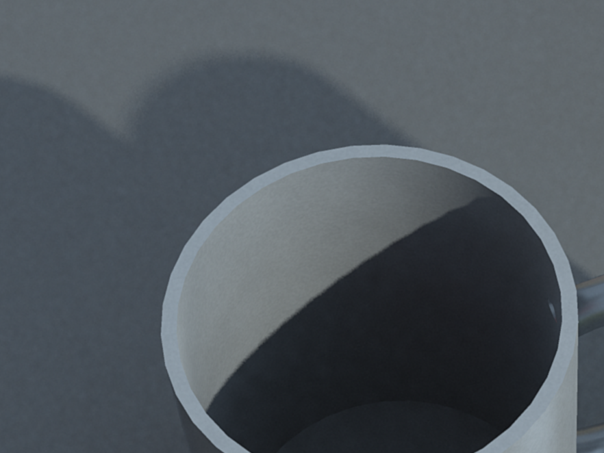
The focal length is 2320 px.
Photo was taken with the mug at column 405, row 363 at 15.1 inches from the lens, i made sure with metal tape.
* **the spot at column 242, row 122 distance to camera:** 17.1 inches
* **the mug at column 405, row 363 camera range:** 15.1 inches
